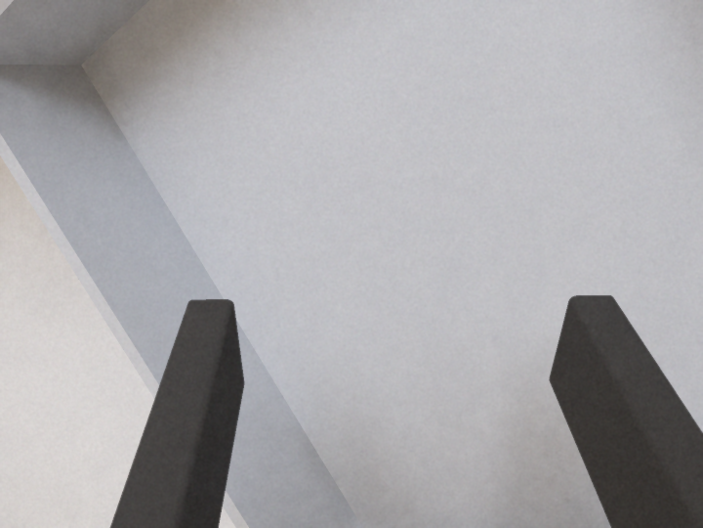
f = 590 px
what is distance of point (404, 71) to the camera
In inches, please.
5.1 in.
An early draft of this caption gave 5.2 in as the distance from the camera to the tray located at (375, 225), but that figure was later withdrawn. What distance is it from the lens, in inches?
5.7 in.
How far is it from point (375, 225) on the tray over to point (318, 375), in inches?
1.8 in.
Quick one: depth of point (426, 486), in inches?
6.3 in.
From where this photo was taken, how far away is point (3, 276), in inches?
7.8 in.
